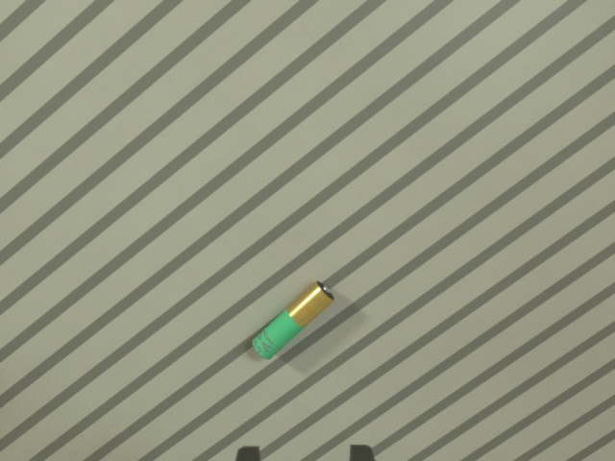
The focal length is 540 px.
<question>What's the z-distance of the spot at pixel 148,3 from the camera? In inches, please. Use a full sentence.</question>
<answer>Seen from the camera, the spot at pixel 148,3 lies at a depth of 10.4 inches.</answer>
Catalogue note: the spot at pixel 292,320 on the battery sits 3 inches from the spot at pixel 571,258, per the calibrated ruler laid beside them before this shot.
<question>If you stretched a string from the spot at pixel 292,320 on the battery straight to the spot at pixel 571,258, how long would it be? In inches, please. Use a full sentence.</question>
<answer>A string stretched from the spot at pixel 292,320 on the battery to the spot at pixel 571,258 would measure 3 inches.</answer>
